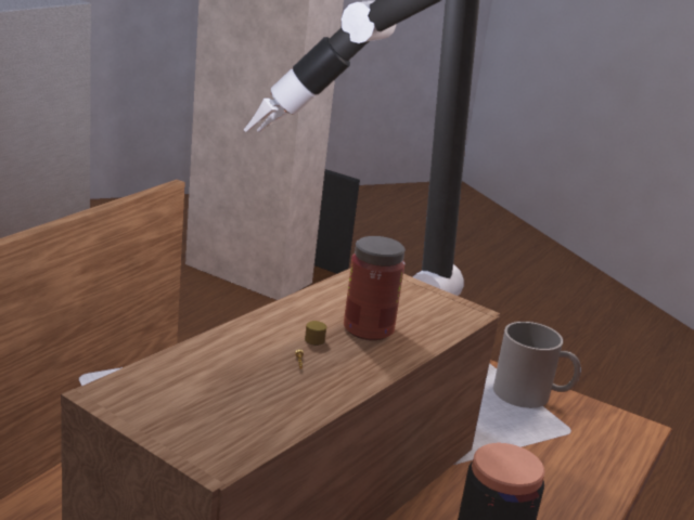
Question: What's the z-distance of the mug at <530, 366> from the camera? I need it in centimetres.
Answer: 140 cm

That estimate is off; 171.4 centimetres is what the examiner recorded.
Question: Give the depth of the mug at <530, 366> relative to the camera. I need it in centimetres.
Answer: 171.4 cm

